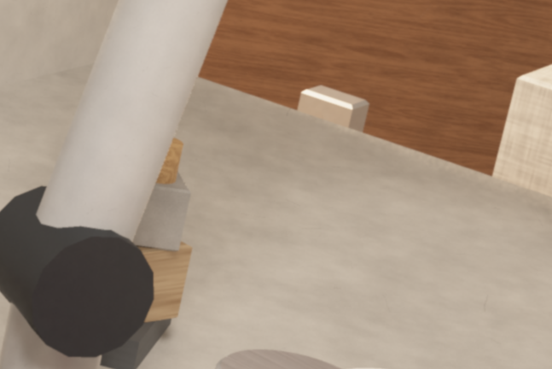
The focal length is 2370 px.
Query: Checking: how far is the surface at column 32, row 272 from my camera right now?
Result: Roughly 1132 mm from the viewpoint.
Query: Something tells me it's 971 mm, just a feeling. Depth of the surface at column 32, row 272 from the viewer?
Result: Around 1132 mm.
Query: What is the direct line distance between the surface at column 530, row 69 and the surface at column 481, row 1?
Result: I get 173 mm.
